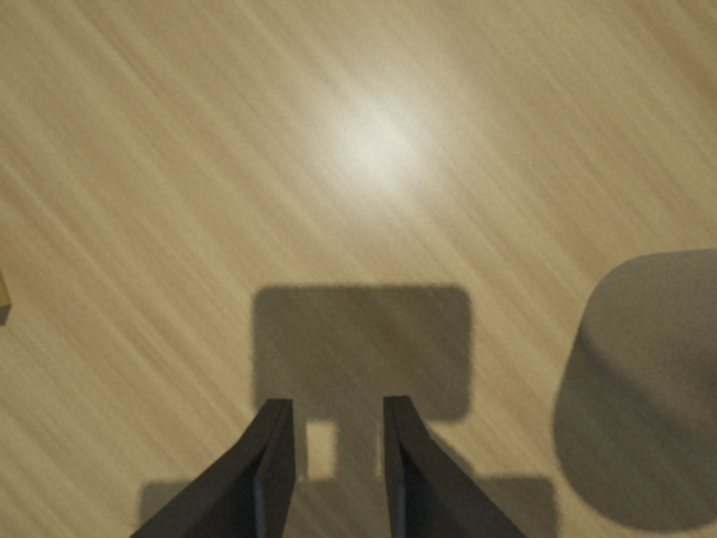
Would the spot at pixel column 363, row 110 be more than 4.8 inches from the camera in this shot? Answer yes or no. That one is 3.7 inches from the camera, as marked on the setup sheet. No
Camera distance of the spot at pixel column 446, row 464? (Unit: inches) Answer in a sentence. The spot at pixel column 446, row 464 sits 2.2 inches from the camera.
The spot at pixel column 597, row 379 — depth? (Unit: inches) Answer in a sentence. The range from the camera to the spot at pixel column 597, row 379 is 3.8 inches.
